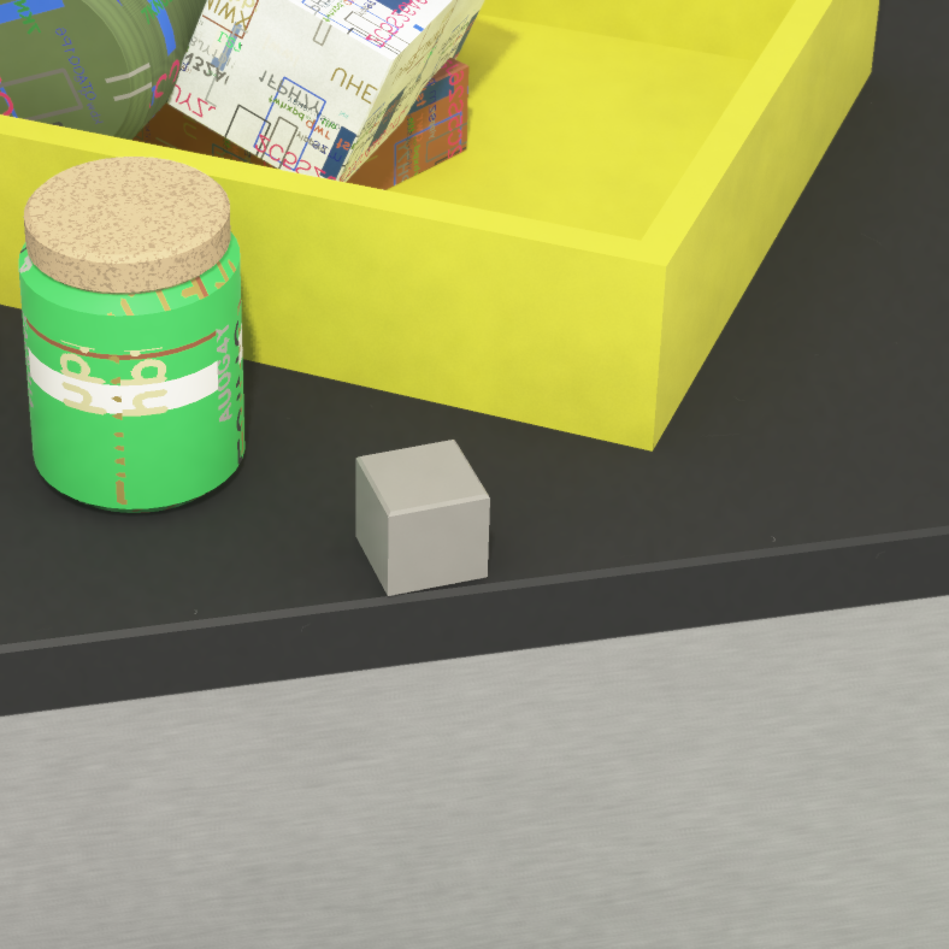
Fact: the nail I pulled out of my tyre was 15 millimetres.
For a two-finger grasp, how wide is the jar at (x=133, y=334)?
Edge to edge, the jar at (x=133, y=334) spans 72 millimetres.
